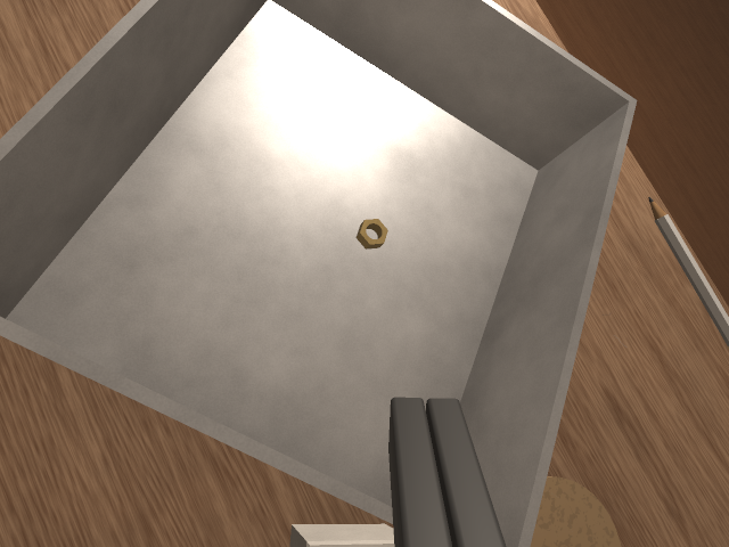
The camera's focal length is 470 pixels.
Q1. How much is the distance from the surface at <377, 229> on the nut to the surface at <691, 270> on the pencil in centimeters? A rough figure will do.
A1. 26

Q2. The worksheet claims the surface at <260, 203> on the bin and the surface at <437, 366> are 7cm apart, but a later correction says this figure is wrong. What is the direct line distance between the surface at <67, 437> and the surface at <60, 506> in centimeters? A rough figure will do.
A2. 3

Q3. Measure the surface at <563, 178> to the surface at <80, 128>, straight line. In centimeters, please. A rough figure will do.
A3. 27

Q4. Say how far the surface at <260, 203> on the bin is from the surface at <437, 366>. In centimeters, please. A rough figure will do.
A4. 14

